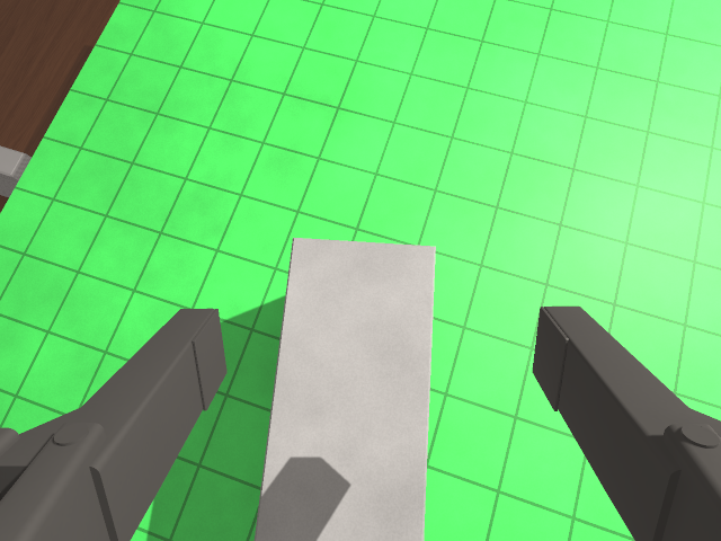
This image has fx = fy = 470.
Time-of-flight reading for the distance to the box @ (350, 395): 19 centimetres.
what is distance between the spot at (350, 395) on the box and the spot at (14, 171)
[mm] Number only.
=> 1129
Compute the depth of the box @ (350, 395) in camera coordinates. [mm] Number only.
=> 190
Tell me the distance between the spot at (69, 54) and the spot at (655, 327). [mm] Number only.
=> 1689
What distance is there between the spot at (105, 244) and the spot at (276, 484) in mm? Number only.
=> 203
